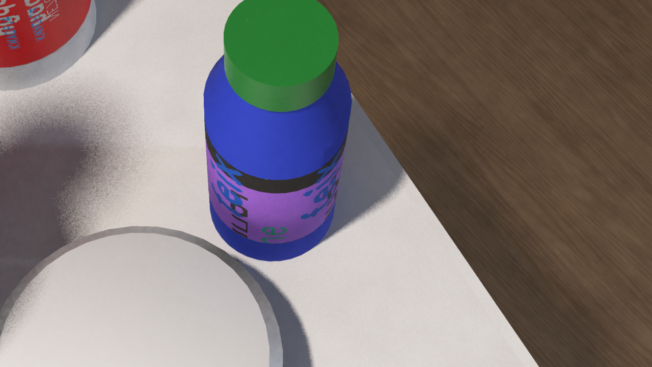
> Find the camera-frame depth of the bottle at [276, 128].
311mm
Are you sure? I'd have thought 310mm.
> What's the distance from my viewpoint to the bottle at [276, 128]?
311mm
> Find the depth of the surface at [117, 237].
345mm
